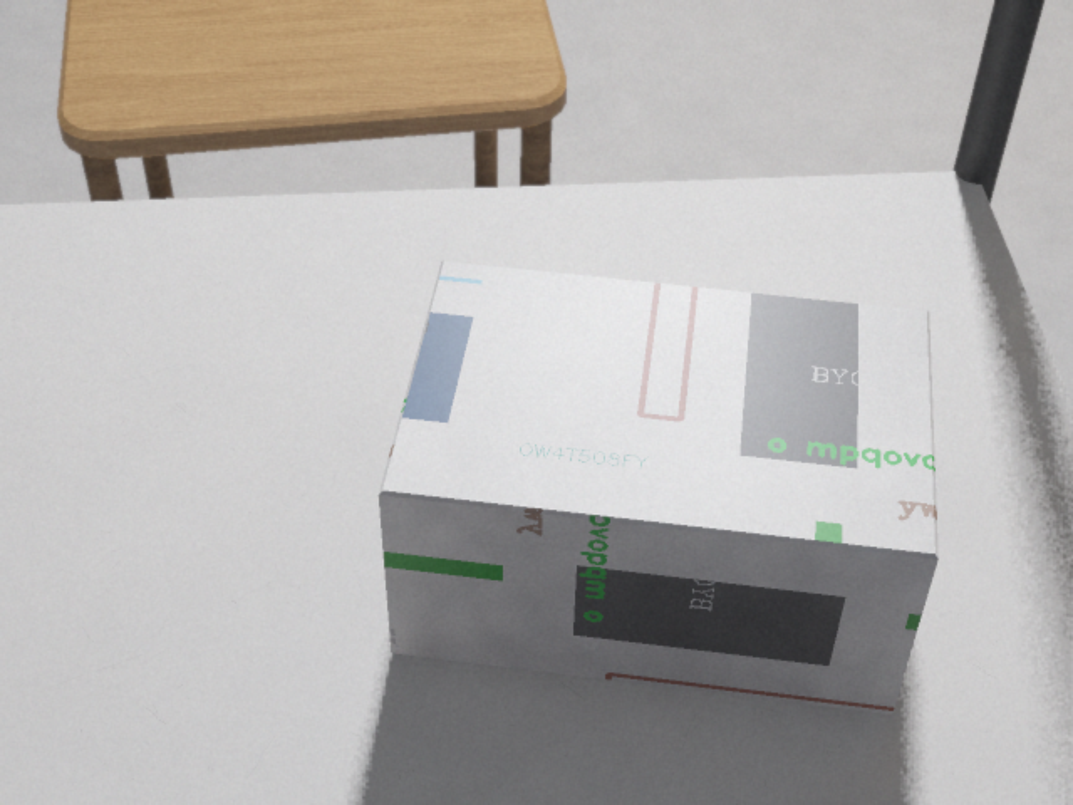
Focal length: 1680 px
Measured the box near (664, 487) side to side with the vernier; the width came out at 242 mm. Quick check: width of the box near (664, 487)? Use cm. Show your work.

Real size ≈ 24.2 cm (as stated)
So the width is 24.2 cm.
